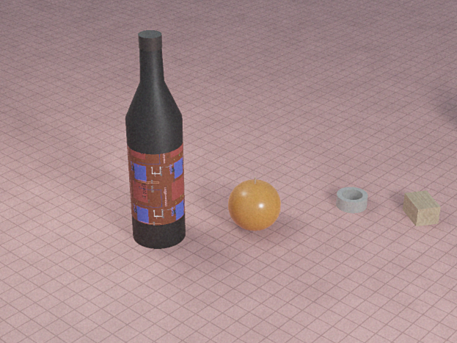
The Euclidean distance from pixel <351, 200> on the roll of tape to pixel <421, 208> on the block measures 106 mm.
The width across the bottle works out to 74 mm.
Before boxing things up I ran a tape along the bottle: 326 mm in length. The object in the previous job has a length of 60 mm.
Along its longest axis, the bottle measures 326 mm.
